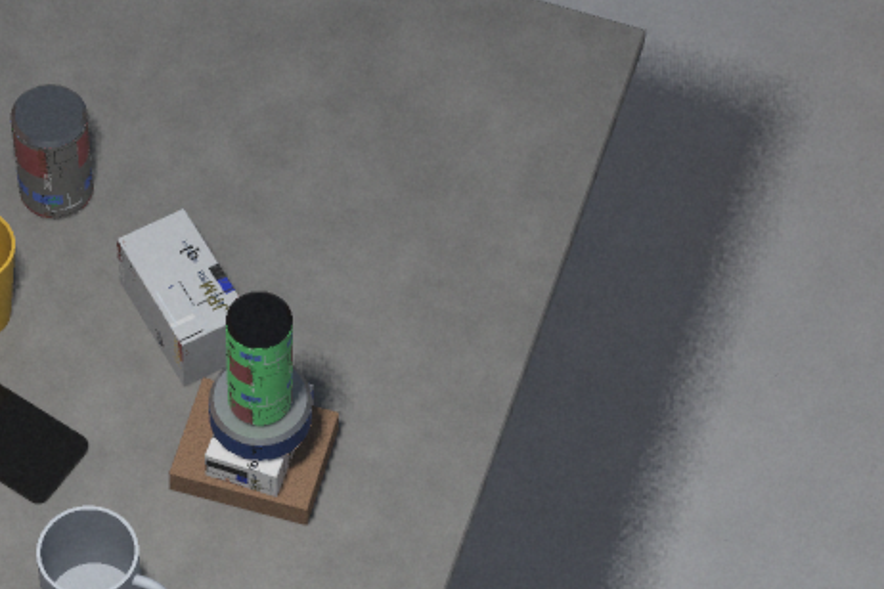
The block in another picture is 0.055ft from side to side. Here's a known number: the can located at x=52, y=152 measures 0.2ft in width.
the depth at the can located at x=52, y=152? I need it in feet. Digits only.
9.5
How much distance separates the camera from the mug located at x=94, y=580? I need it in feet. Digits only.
9.2
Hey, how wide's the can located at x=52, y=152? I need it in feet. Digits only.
0.2
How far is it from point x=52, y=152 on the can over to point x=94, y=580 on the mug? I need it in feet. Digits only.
1.2
